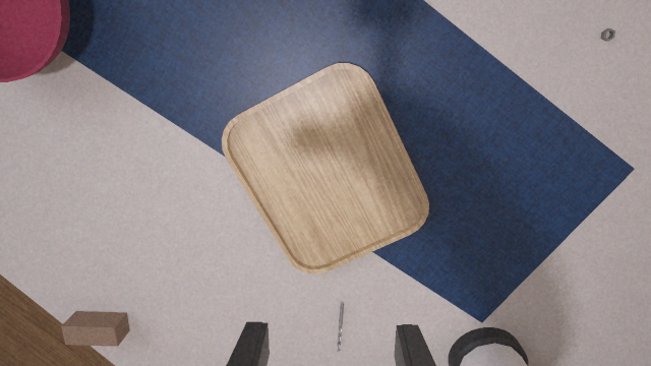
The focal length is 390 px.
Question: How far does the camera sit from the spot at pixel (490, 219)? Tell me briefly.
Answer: Around 427 mm.

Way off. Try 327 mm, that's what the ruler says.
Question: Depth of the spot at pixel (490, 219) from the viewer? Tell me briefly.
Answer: Based on your figure, 327 mm.

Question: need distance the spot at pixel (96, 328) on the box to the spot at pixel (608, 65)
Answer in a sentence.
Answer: It comes to 464 mm.

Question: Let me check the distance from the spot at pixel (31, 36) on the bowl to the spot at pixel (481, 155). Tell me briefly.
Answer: Straight line: 349 mm.

